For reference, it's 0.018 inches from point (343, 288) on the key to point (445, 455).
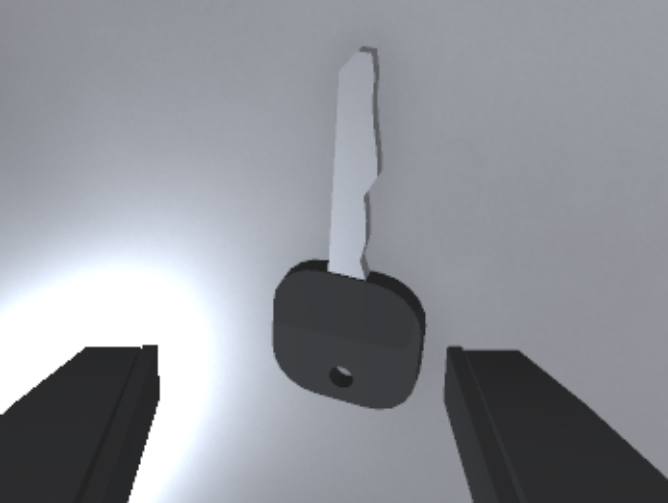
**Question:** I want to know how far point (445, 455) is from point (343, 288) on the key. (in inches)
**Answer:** I think there's been a mix-up: it looks like 1.4 inches, not 0.018 inches.

